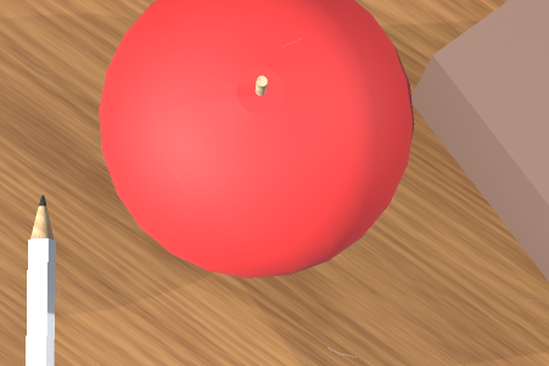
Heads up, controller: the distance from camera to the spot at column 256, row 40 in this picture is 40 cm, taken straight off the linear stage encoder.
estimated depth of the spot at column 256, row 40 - 40 cm
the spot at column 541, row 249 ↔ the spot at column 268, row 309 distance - 6.5 cm
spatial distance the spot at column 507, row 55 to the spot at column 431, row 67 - 1.7 cm
